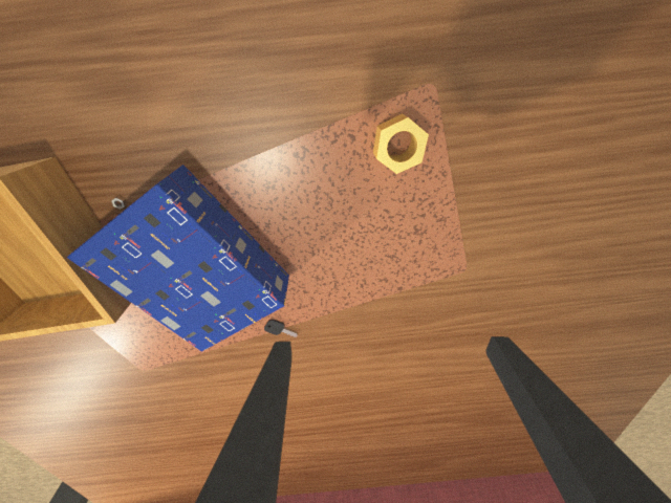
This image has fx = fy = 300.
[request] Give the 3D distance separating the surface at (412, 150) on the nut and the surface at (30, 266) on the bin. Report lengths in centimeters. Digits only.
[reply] 39.8
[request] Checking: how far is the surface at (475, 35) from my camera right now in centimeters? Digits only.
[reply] 22
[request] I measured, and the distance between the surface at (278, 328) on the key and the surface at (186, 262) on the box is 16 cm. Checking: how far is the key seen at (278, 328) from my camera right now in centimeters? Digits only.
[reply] 38.4
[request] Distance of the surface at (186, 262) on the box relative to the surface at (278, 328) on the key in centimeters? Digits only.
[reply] 16
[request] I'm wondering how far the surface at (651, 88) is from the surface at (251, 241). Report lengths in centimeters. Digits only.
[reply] 38.1
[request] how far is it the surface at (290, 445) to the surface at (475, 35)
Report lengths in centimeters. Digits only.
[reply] 65.1
